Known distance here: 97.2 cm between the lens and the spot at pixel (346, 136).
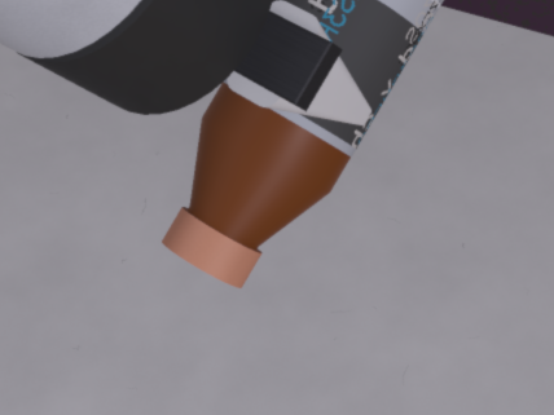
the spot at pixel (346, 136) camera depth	97.2 cm
